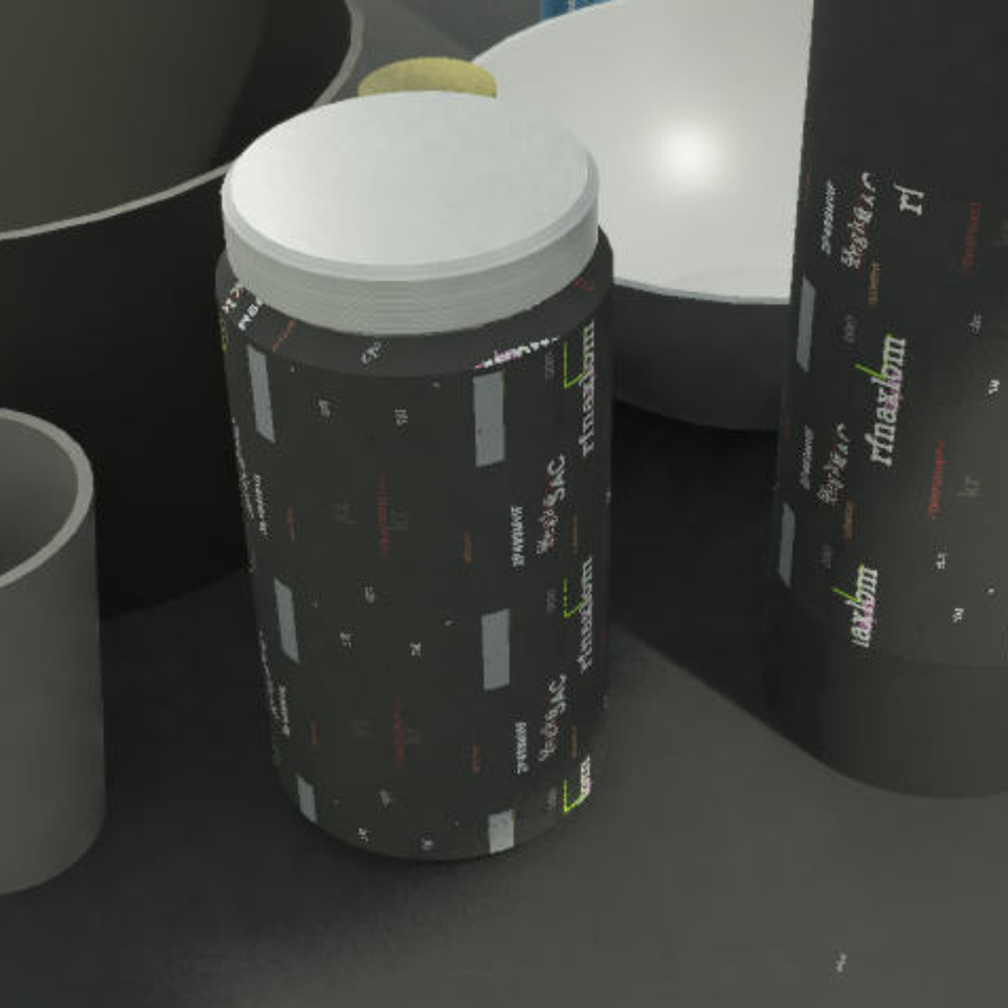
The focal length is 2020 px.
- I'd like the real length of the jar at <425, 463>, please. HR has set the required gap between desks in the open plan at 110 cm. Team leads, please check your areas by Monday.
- 16.3 cm.
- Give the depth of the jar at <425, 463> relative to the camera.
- 37.3 cm.
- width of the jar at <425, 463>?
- 7.4 cm.
